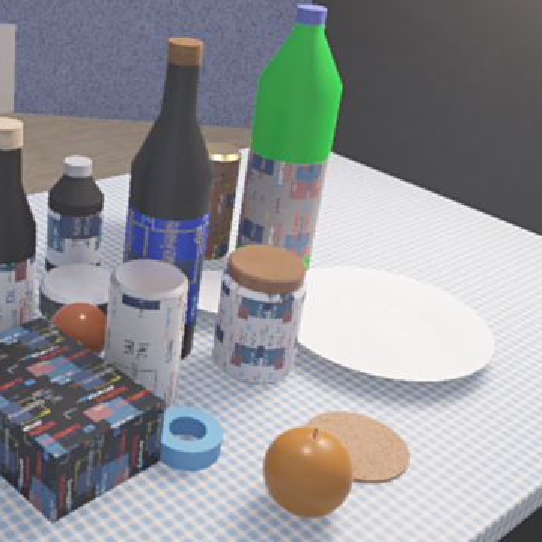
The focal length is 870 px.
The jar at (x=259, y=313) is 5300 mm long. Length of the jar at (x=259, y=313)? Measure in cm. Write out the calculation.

5300 mm can't be right, so I'll go by the picture.
Depth ≈ 80.2 cm
Edge pixels: (250, 383), (269, 248)
Size in pixels = √((269 - 250)² + (383 - 248)²) = 136 px
True size = depth · size in pixels / focal length = 80.2 · 136 / 870 = 12.5 cm
